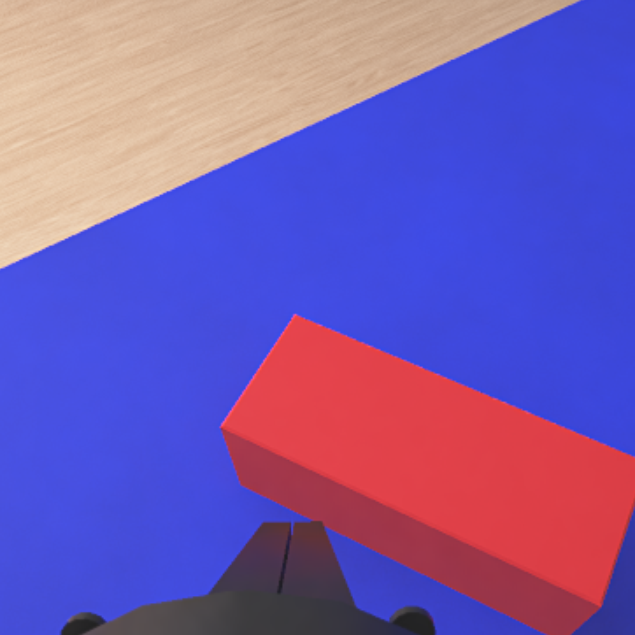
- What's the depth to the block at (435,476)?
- 0.191 metres
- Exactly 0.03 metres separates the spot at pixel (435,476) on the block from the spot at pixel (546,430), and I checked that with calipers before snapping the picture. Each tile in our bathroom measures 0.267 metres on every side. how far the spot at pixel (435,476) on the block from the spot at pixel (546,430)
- 0.03 metres
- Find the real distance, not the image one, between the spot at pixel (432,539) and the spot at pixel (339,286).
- 0.105 metres
